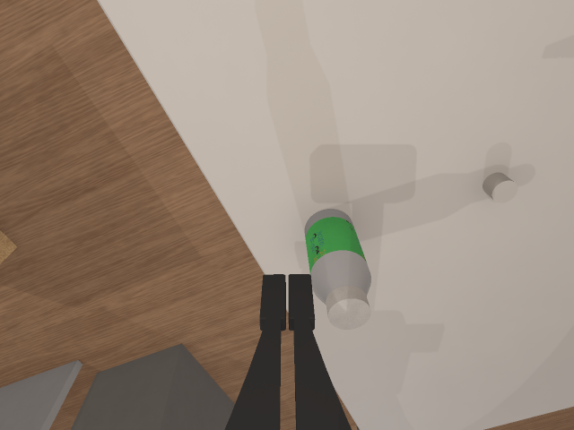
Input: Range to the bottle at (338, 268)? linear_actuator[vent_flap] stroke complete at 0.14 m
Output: 0.272 m.
